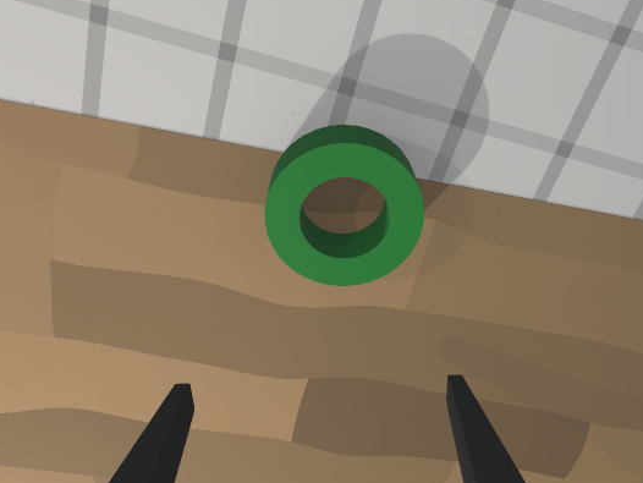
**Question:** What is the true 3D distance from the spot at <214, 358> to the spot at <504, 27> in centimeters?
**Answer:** 17.7cm

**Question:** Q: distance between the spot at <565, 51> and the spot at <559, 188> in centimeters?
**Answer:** 5.1cm

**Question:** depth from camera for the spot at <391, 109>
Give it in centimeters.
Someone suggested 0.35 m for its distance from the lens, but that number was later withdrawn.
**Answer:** 21.7cm

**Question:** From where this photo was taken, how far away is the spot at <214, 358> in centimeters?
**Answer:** 27.1cm

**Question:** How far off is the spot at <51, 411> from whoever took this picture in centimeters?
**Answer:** 28.5cm

